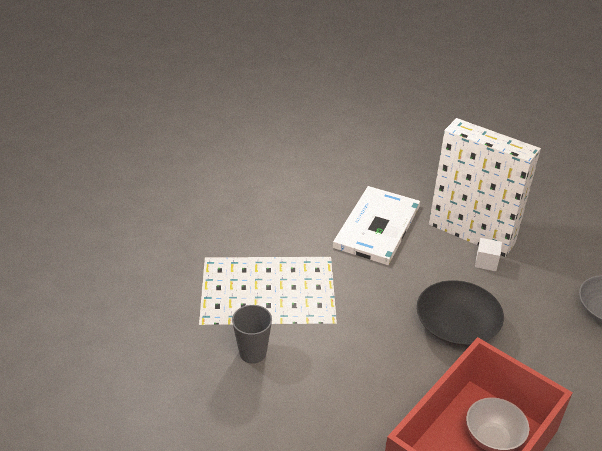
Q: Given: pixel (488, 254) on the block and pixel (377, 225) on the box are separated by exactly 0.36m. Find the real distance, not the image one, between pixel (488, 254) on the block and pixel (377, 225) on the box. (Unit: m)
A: 0.36m
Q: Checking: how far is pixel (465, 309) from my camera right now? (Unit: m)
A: About 2.3m
